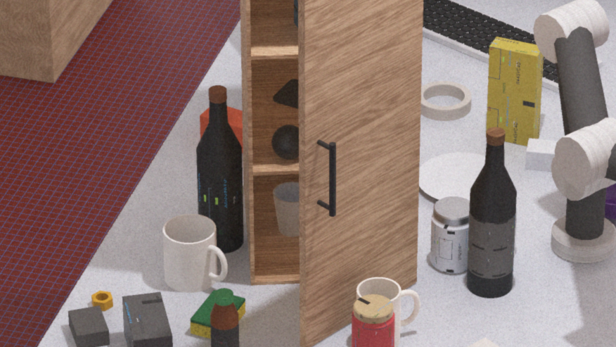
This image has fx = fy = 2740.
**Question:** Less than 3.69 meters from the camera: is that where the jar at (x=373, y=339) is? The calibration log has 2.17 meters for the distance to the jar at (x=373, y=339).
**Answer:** yes

